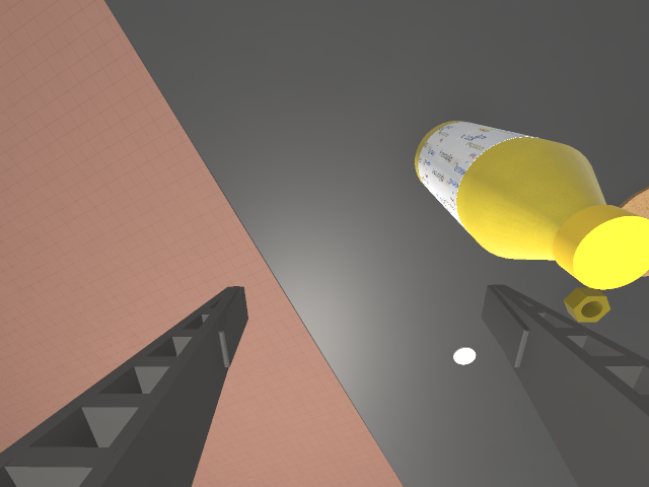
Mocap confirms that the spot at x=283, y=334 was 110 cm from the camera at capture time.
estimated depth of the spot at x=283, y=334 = 110 cm.
